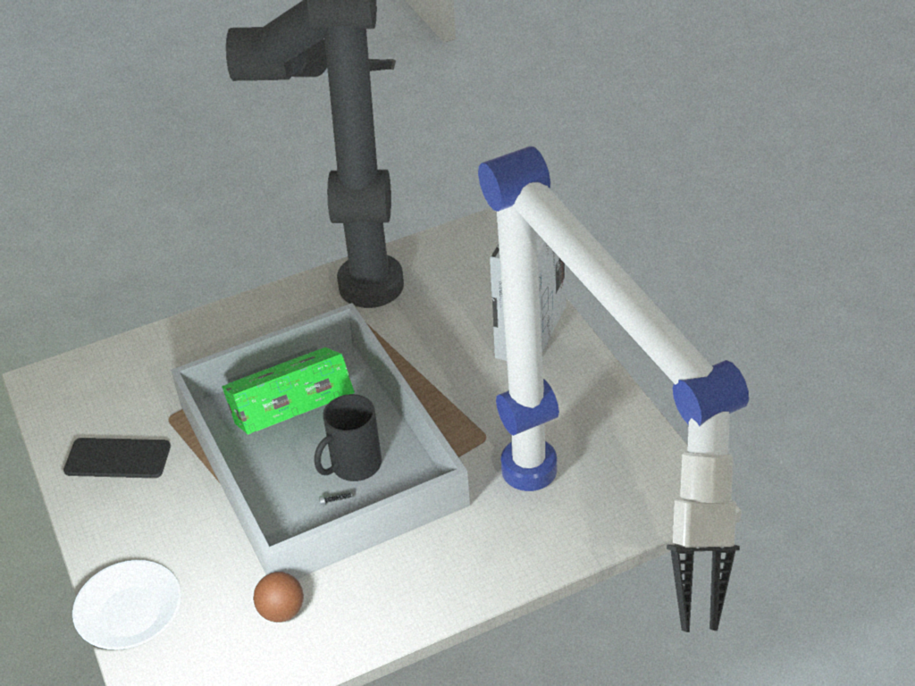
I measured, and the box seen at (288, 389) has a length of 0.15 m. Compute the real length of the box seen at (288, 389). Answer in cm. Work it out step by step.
Physical size = 15.0 cm (from the question)
No estimate is needed, so the answer is 15.0 cm.
